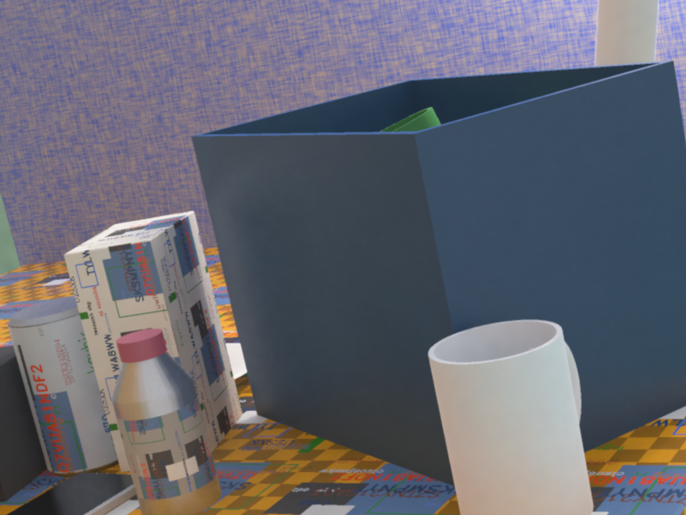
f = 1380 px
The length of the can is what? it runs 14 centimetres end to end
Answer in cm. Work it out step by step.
Real span ~ 14.0 cm (as stated)
So the length is 14.0 cm.
